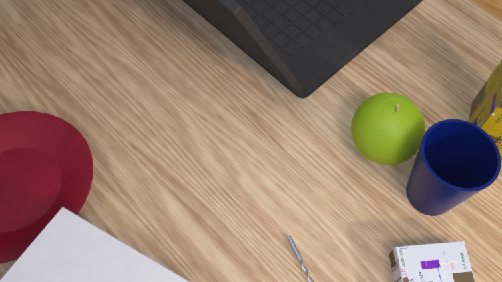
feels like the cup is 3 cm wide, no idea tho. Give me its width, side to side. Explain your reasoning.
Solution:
Distance: about 45.9 cm
Edge pixels: (406, 188), (490, 137)
Apparent size = sqrt((490 - 406)^2 + (188 - 137)^2) = 98 px
Focal length: about 480 px
True size = distance * apparent size / focal length = 45.9 * 98 / 480 = 9.4 cm
